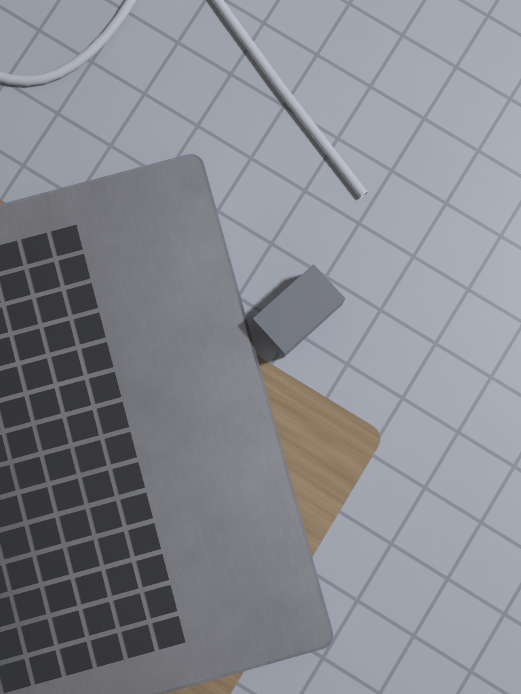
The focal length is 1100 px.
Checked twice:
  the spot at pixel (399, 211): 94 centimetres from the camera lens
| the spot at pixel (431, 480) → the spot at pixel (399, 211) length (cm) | 23 |
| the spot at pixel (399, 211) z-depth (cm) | 94 |
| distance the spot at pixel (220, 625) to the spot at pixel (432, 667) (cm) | 17.7 |
